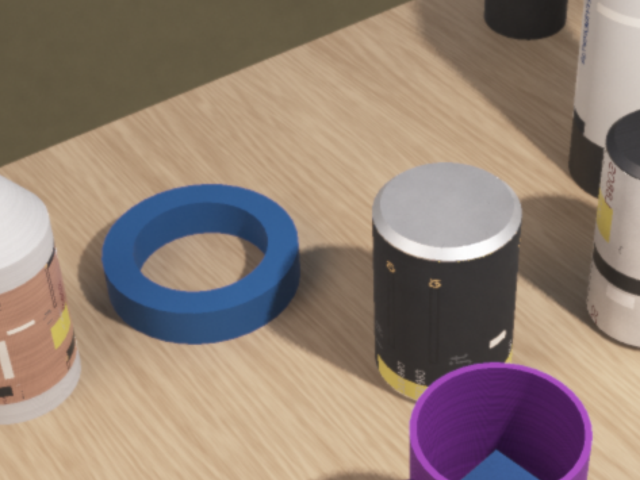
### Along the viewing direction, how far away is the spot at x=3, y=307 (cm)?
Approximately 69.2 centimetres.

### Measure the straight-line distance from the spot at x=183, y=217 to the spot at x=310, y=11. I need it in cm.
It comes to 150.9 centimetres.

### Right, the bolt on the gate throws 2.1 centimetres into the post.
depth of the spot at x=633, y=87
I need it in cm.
79.7 centimetres from the camera.

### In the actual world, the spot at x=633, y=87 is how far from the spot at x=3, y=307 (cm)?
Approximately 36.7 centimetres.

